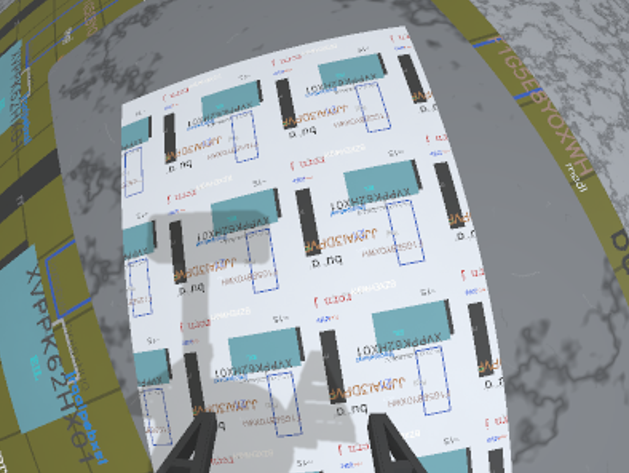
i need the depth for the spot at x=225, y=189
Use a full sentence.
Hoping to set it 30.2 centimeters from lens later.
The spot at x=225, y=189 sits 23.7 centimeters from the camera.

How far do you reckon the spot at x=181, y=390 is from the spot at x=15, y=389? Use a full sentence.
As the crow flies, the spot at x=181, y=390 to the spot at x=15, y=389 is 15.9 centimeters.

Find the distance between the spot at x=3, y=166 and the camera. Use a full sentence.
Seen from the camera, the spot at x=3, y=166 lies at a depth of 28.8 centimeters.

